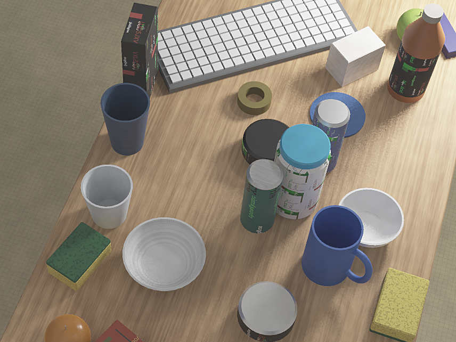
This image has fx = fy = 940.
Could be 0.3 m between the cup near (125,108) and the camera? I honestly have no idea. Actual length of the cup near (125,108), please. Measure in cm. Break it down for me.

Depth: about 148.4 cm
Opposite edges: (125, 83), (125, 155)
Apparent size = 155 - 83 = 72 px
Real size = depth * apparent size / focal length = 148.4 * 72 / 940 = 11.4 cm
